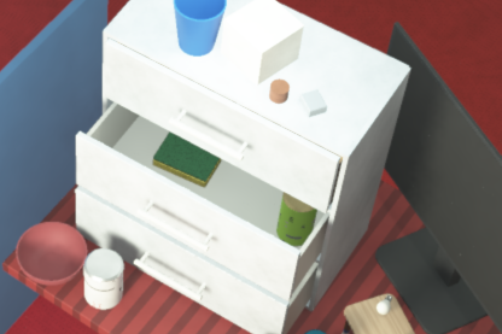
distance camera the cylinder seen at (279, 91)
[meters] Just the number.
2.47
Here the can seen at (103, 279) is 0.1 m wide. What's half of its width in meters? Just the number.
0.05
